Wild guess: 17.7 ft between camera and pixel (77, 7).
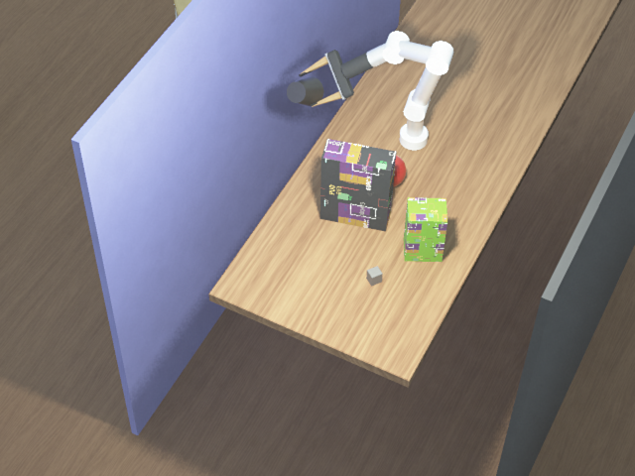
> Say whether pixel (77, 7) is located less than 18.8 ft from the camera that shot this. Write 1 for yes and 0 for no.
1
